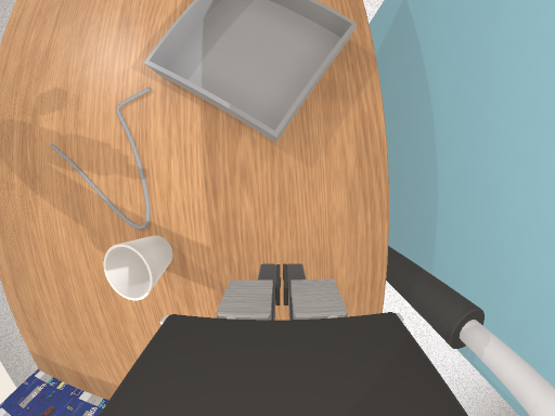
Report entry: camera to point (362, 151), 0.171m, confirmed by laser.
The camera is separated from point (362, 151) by 0.171m.
